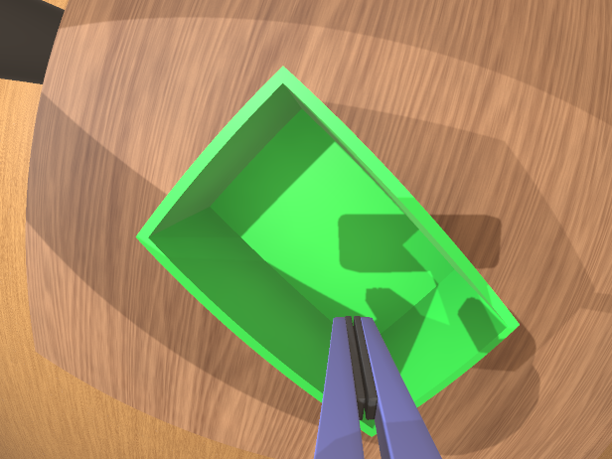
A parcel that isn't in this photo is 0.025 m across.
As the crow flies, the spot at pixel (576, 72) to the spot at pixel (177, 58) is 0.205 m.
